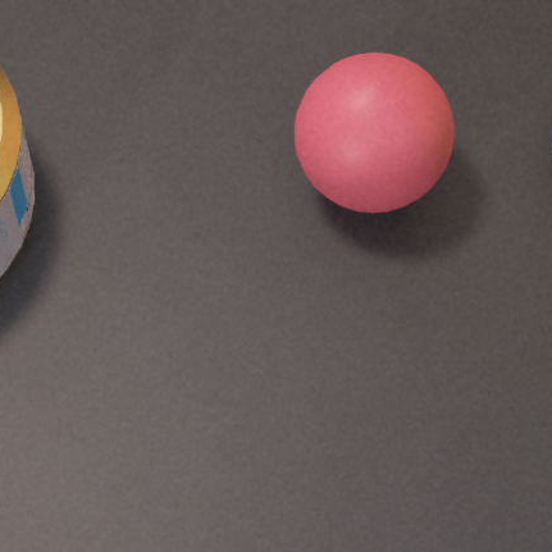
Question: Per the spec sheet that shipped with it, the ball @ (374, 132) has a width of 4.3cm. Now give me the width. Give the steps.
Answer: Actual size = 4.3 cm, as given
No estimate is needed, so the answer is 4.3 cm.
